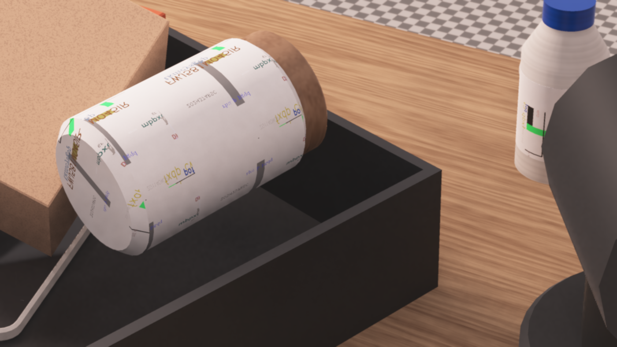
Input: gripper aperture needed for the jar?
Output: 7.4 cm
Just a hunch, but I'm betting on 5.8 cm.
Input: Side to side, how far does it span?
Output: 7.4 cm
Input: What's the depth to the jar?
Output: 76.3 cm
